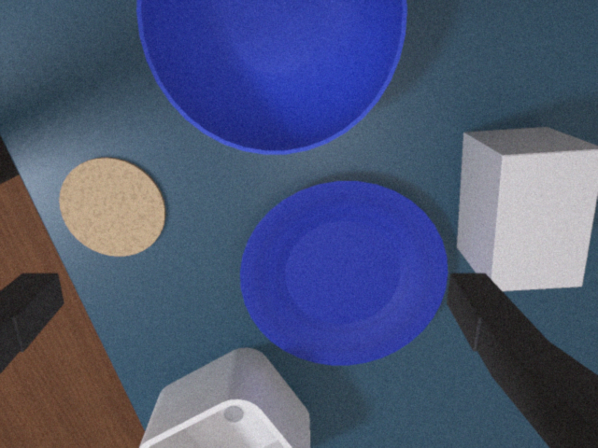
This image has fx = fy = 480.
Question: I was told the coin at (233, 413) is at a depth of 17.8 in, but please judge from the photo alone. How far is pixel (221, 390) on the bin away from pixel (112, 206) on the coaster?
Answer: 7.7 in

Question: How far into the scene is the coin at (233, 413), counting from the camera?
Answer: 20.6 in

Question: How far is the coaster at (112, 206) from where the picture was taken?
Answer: 17.2 in

